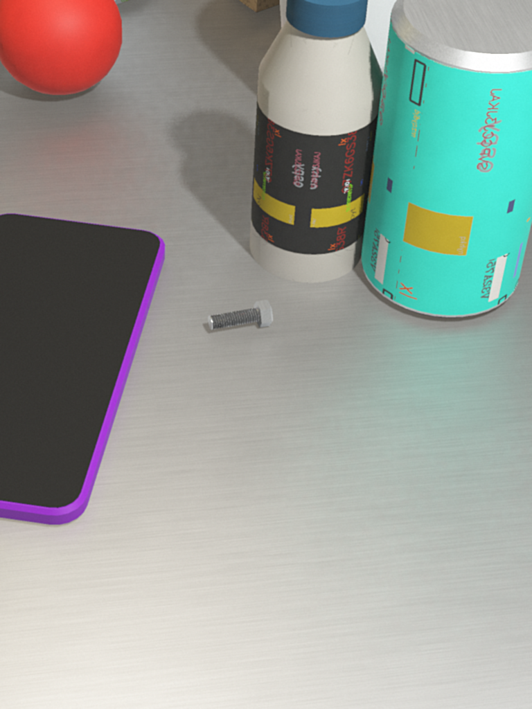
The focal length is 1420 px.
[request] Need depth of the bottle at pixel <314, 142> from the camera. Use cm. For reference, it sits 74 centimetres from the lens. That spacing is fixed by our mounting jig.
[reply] 74 centimetres
